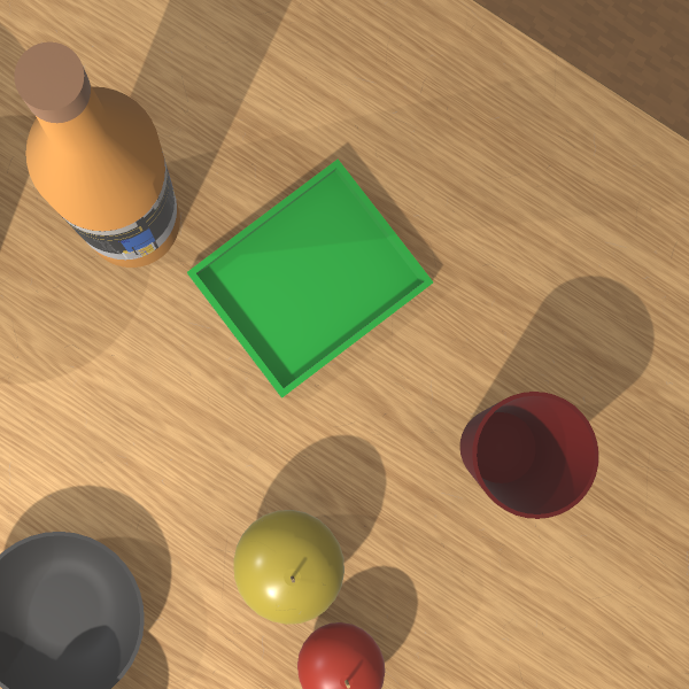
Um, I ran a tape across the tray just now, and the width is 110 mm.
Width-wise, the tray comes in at 110 mm.
